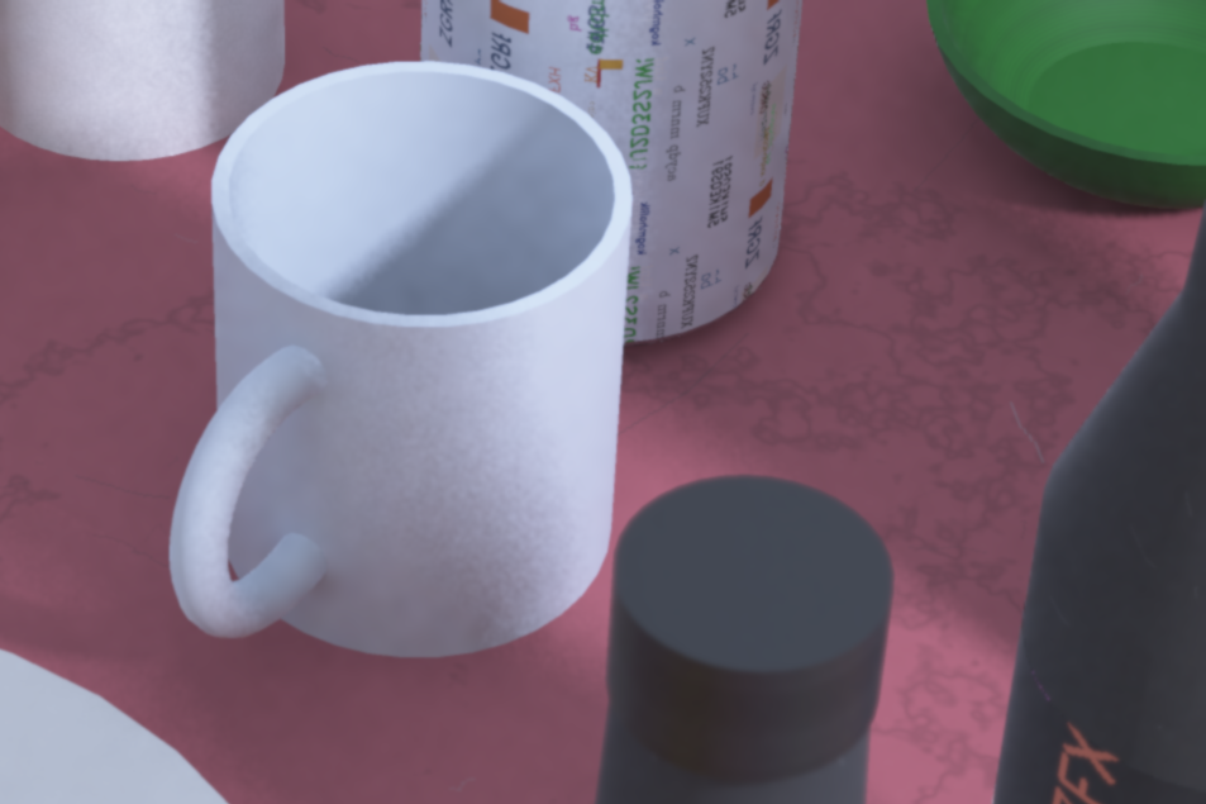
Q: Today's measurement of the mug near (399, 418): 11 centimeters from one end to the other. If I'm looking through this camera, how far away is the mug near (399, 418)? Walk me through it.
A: Actual span ≈ 11.0 cm (as stated)
Edges: (377, 654), (442, 62)
Apparent span = √((442 - 377)² + (654 - 62)²) = 596 px
Focal length ≈ 4050 px
Distance from the camera = focal length · actual span / apparent span = 4050 · 11.0 / 596 = 74.7 cm
